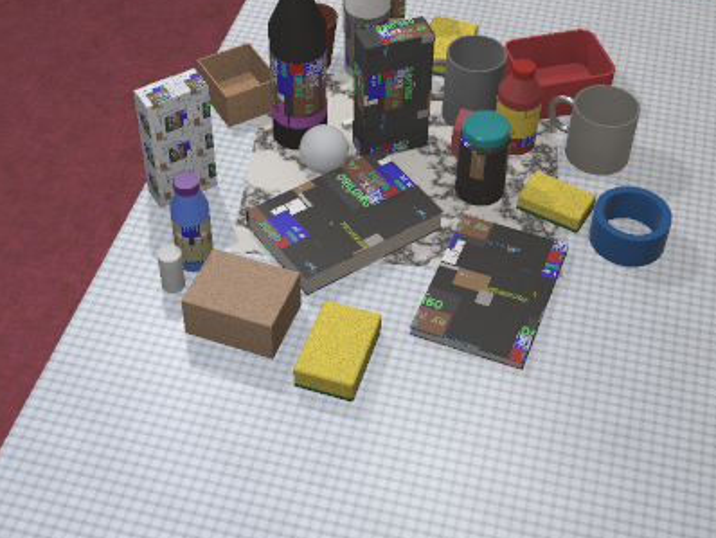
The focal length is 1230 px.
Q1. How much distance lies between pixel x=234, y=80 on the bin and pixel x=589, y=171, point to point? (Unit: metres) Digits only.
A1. 0.53

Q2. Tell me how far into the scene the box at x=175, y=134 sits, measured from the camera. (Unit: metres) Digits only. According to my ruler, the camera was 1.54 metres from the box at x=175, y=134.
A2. 1.54

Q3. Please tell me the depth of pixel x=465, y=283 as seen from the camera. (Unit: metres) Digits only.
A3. 1.52

